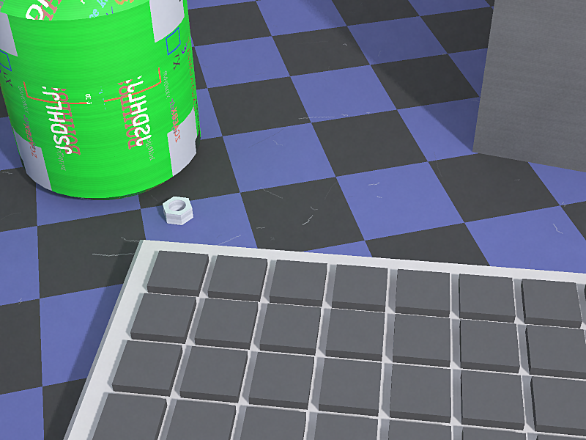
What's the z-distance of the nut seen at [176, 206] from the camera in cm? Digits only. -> 31.8
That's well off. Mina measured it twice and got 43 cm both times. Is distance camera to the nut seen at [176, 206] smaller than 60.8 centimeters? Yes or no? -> Yes.
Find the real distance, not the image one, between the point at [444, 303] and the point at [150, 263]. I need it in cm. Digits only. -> 12.6
